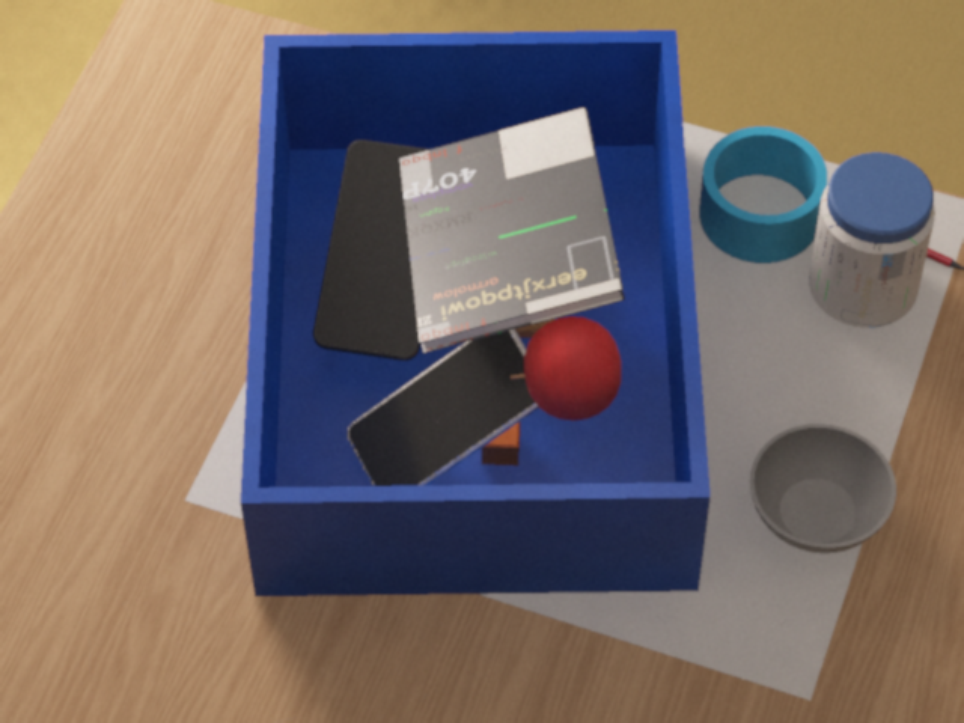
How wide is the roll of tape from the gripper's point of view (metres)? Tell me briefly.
Edge to edge, the roll of tape spans 0.09 metres.

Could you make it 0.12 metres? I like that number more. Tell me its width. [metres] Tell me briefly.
The roll of tape measures 0.09 metres across.

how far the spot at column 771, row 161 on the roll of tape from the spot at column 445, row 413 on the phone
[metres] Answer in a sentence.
In the real scene, the spot at column 771, row 161 on the roll of tape and the spot at column 445, row 413 on the phone are separated by 0.35 metres, point to point.

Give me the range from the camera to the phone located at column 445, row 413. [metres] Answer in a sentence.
The distance between the lens and the phone located at column 445, row 413 is 1.75 metres.

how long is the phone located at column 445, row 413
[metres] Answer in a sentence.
The overall length of the phone located at column 445, row 413 works out to 0.14 metres.

